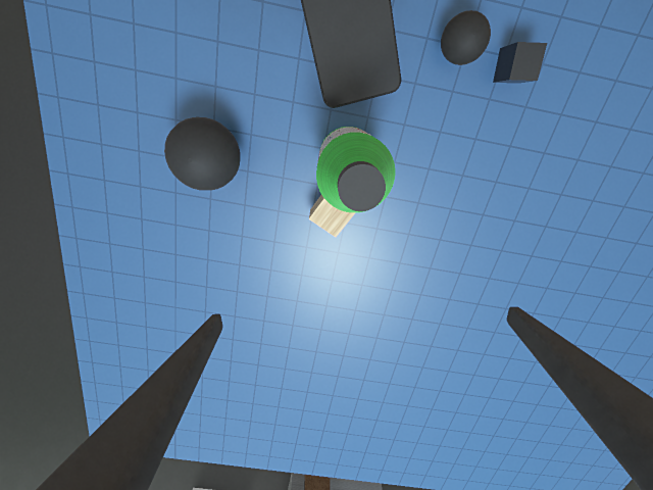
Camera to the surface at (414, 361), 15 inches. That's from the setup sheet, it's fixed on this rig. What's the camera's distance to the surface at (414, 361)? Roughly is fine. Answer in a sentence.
That's given as 15 inches.
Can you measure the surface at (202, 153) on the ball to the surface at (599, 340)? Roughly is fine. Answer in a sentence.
It comes to 18 inches.
